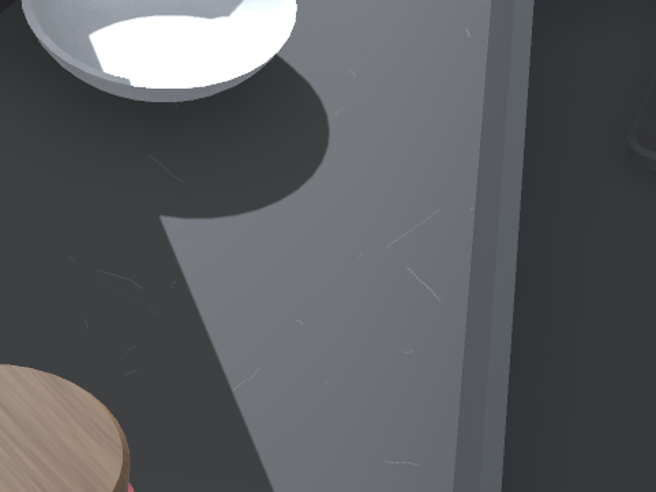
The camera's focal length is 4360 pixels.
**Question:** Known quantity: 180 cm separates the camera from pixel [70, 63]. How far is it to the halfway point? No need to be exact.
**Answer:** That would be 90 cm.

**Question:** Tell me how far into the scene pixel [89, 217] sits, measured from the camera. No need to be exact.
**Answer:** 178 cm.

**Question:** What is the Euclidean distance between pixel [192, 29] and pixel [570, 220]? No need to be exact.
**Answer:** It comes to 19 cm.

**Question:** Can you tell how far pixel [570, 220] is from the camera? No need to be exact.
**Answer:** 179 cm from the camera.

